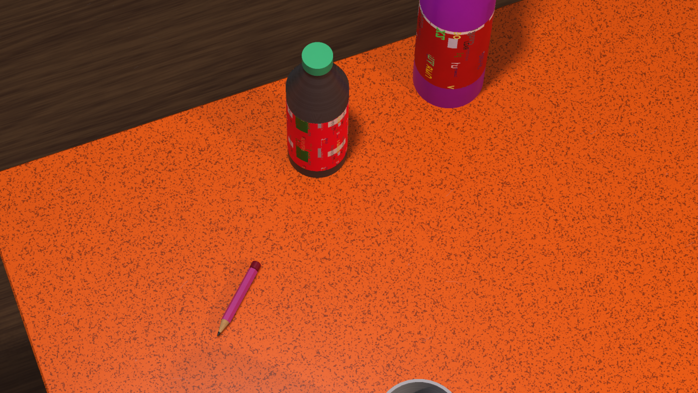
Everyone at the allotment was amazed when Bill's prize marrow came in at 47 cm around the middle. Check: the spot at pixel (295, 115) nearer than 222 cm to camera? yes
